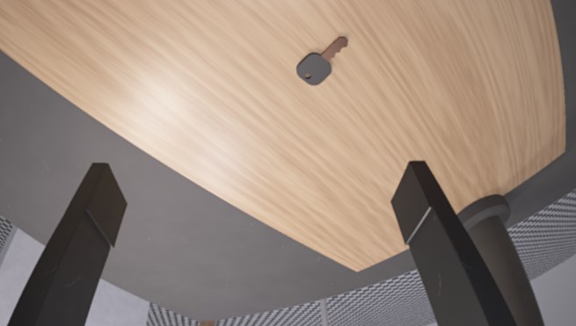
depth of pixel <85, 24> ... 15.2 cm
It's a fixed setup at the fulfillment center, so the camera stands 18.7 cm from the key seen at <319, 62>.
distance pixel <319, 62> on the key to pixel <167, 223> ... 23.5 cm
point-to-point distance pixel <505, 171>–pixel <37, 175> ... 52.1 cm
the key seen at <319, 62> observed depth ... 18.7 cm
